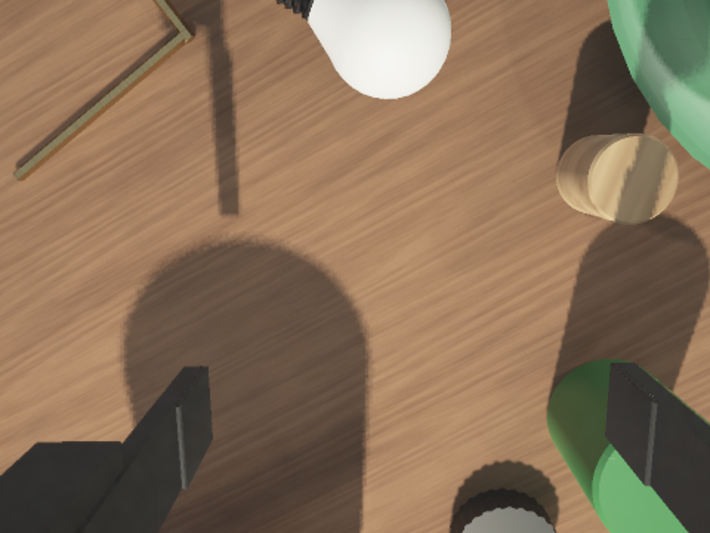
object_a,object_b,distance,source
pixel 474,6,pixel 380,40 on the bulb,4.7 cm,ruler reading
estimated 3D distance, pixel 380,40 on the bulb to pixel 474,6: 4.7 cm
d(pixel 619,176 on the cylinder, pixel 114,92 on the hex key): 15 cm
